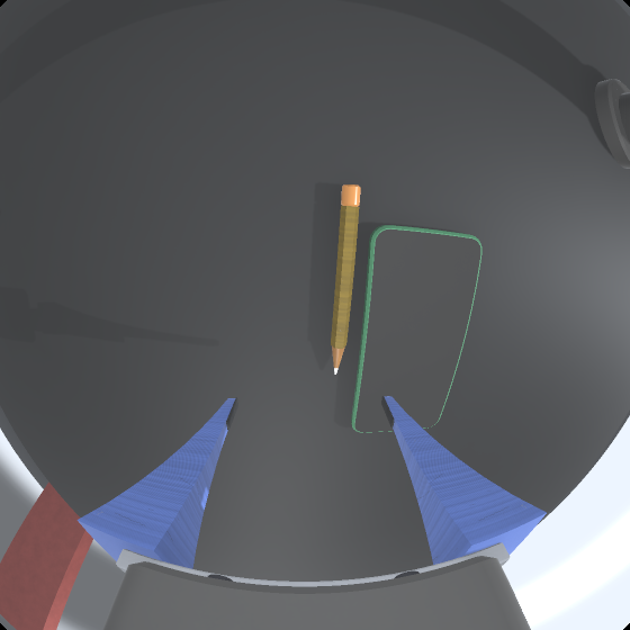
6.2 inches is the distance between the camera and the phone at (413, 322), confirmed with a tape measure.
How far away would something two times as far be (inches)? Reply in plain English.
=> That comes to 12.4 inches.
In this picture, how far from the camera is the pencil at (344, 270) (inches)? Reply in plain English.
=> Depth: 5.7 inches.
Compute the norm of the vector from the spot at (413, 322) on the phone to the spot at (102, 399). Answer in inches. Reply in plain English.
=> 10.7 inches
